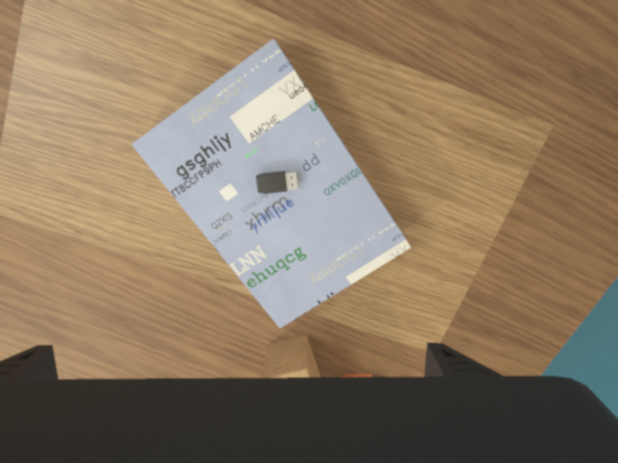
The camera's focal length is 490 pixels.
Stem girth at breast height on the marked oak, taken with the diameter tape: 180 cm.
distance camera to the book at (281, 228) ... 42.1 cm
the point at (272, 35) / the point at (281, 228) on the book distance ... 16 cm
